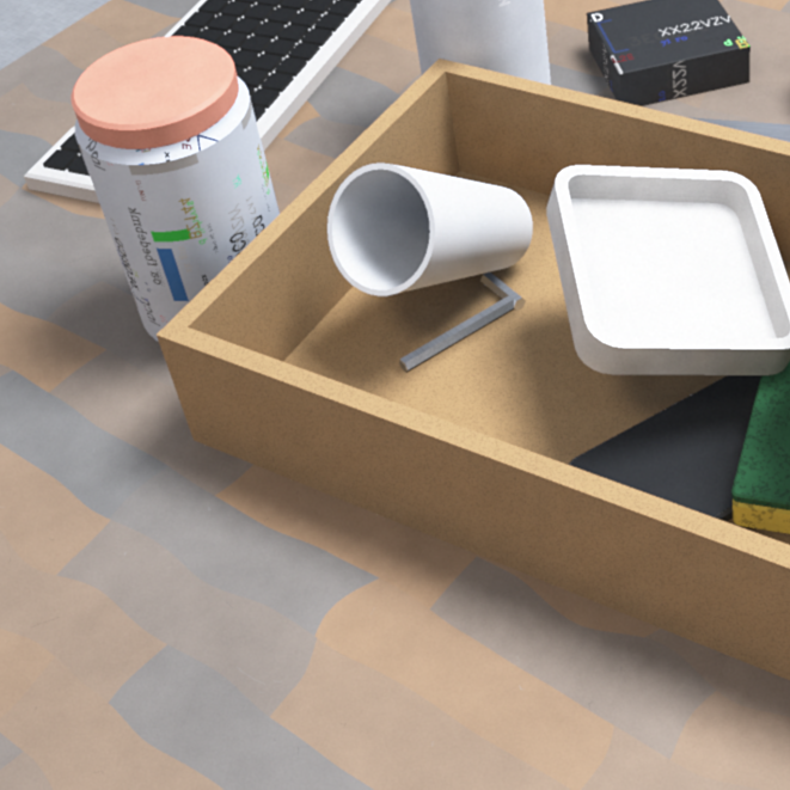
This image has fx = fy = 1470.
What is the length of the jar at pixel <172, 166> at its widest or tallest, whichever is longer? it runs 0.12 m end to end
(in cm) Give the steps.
Real size ≈ 12.0 cm (as stated)
Answer: 12.0 cm
